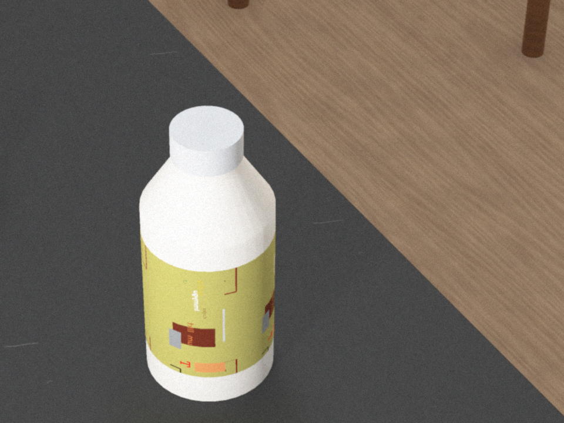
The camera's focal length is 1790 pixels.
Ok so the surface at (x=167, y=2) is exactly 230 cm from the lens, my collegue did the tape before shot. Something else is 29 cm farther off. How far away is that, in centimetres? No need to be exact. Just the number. 259
